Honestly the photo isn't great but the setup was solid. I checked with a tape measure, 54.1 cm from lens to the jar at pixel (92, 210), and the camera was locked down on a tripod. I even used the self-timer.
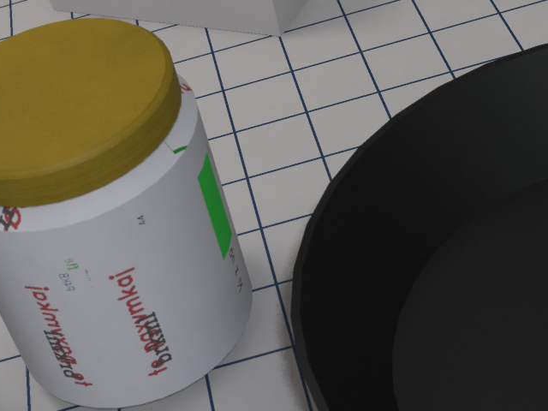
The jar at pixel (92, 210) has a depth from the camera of 54.1 cm.
